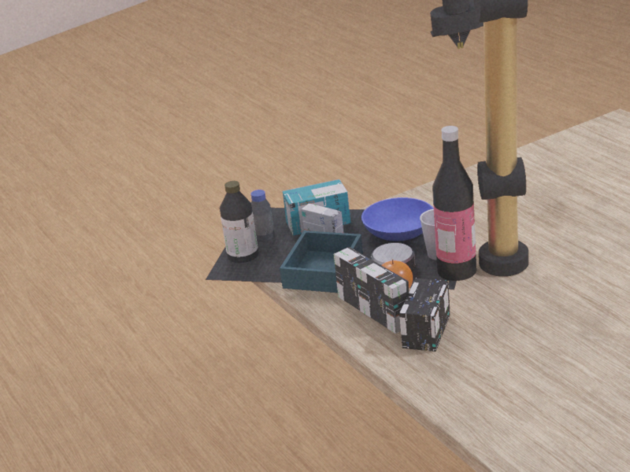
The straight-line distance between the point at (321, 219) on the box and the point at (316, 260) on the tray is 0.09 meters.
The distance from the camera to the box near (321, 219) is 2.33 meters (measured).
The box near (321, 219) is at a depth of 2.33 meters.
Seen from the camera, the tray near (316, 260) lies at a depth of 2.3 meters.
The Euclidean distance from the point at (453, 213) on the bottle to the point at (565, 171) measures 0.53 meters.
